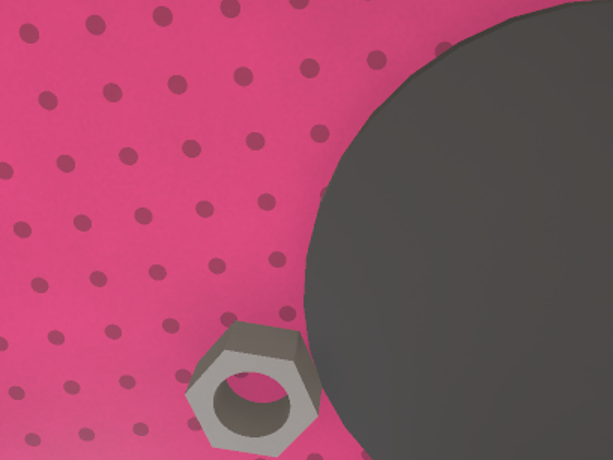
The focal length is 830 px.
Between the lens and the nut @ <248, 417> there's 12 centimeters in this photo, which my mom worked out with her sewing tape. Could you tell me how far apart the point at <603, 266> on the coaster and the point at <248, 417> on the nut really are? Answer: 5.4 centimeters
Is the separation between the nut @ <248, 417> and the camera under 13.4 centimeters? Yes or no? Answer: yes
